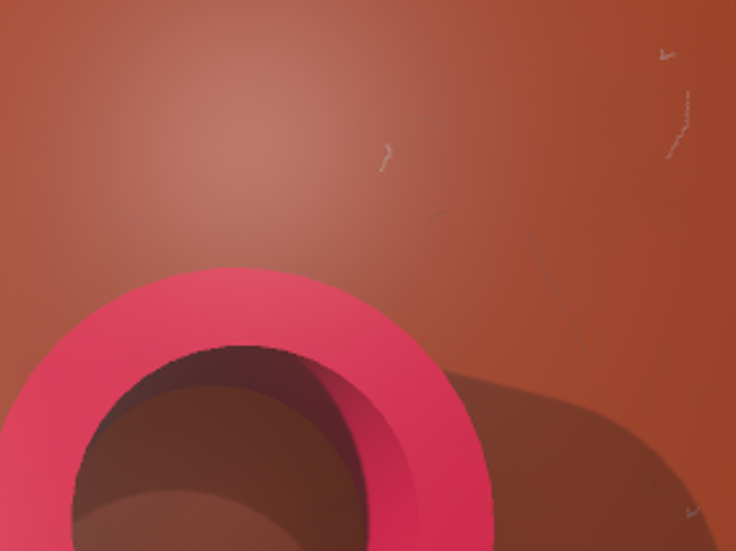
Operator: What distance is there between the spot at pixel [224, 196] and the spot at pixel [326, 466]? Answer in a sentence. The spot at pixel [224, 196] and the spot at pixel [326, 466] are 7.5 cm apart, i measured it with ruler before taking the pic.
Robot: Measured in 3D, the distance from the spot at pixel [224, 196] to the spot at pixel [326, 466] is 7.5 cm.
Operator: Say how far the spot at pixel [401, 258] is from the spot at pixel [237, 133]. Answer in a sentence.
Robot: The 3D distance between the spot at pixel [401, 258] and the spot at pixel [237, 133] comes to 5.4 cm.
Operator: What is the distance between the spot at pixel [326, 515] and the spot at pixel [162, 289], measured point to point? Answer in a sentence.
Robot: A string stretched from the spot at pixel [326, 515] to the spot at pixel [162, 289] would measure 8.1 cm.
